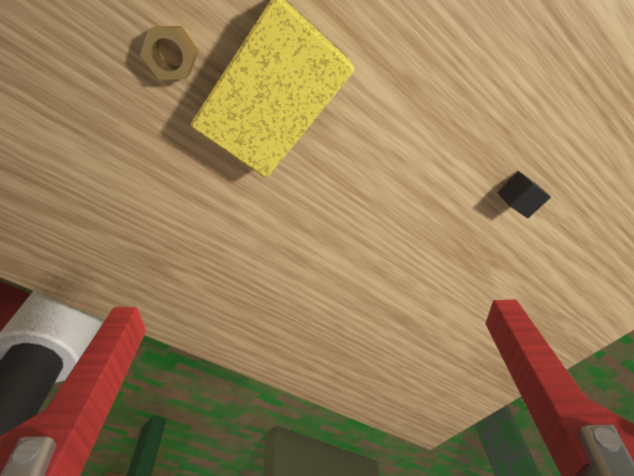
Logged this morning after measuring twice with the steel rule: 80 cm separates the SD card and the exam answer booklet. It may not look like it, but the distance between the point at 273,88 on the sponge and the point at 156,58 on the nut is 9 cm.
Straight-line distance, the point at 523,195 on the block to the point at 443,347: 24 cm.
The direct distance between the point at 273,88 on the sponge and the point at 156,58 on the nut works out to 9 cm.
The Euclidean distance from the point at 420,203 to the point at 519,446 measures 179 cm.
